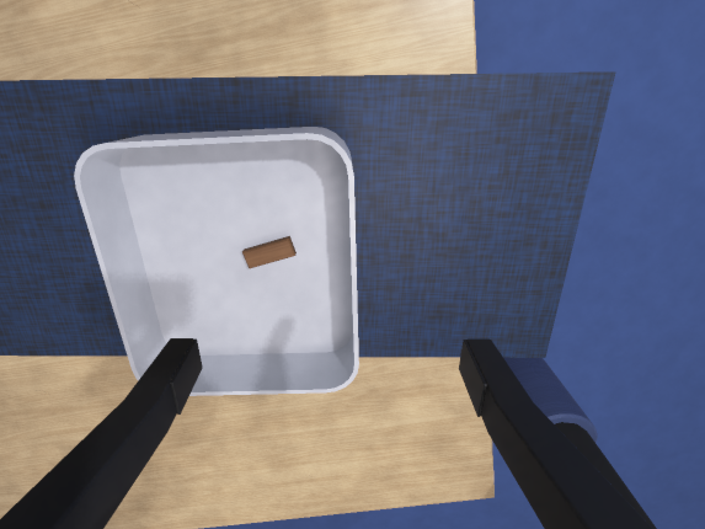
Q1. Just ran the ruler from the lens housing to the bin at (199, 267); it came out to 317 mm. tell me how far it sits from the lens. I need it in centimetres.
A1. 31.7 cm

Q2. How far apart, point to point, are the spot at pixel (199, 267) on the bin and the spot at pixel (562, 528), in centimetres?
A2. 30 cm

